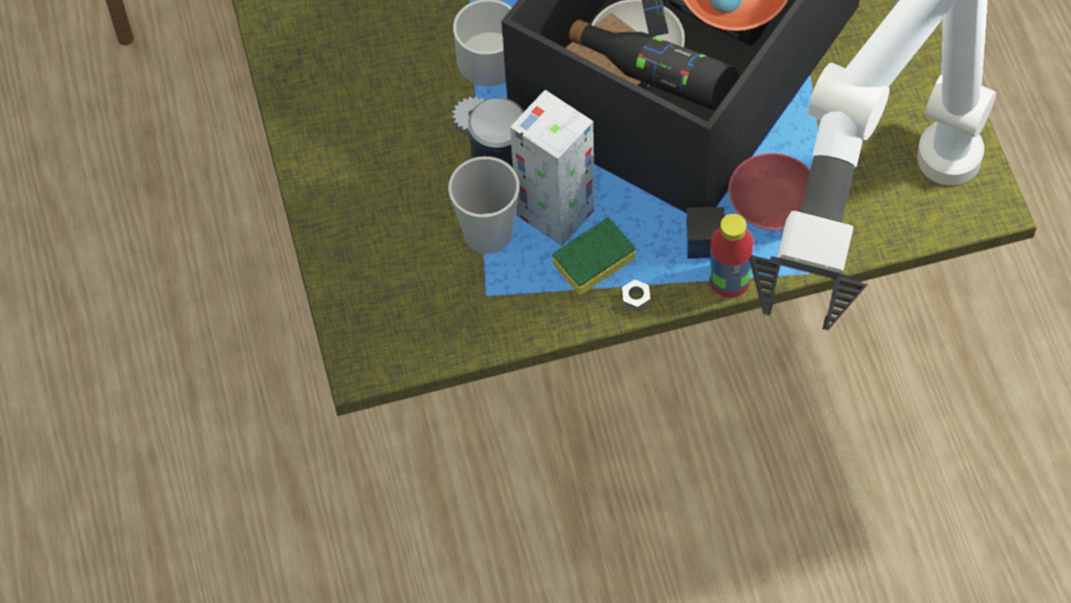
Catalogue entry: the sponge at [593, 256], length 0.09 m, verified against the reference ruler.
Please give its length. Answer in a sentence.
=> The longest visible dimension of the sponge at [593, 256] is 0.09 m.
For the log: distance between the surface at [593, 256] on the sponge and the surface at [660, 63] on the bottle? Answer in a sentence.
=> Measured point to point, the surface at [593, 256] on the sponge and the surface at [660, 63] on the bottle are 0.24 m apart.
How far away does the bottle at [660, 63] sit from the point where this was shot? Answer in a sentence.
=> The distance from the camera to the bottle at [660, 63] is 2.93 m.
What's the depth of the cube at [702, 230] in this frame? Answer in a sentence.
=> The distance from the camera to the cube at [702, 230] is 2.93 m.
